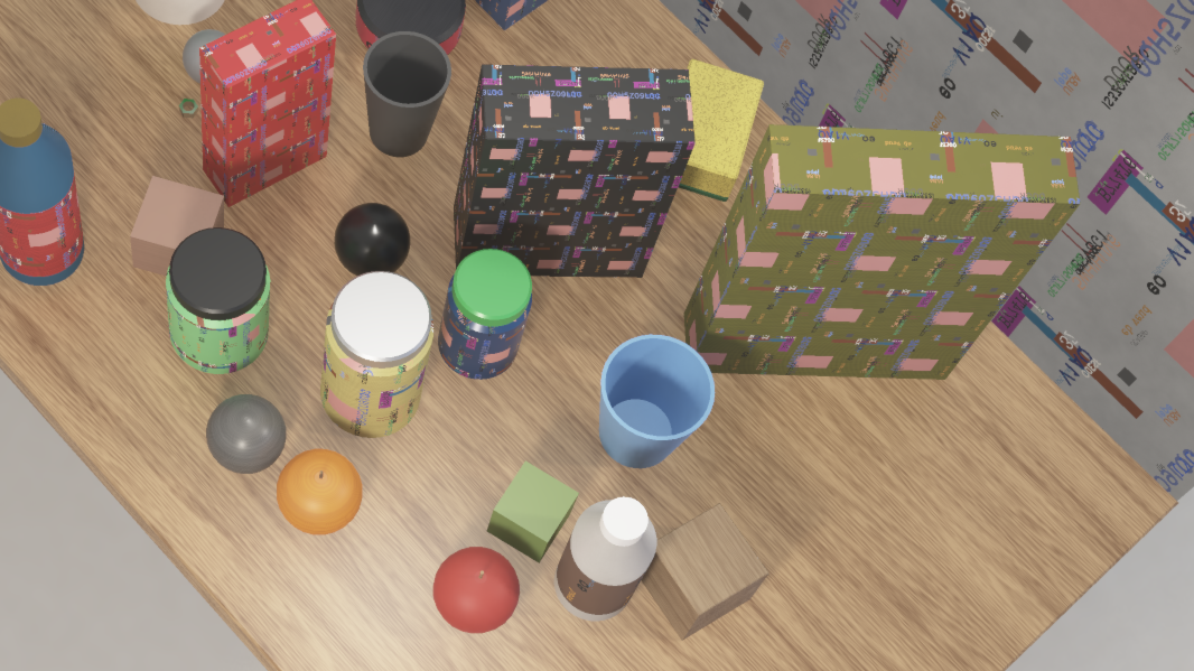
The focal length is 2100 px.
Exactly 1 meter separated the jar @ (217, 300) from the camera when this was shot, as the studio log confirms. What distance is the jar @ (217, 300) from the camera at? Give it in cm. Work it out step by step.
Distance from the camera ~ 100.0 cm (from the question)
So the depth is 100.0 cm.
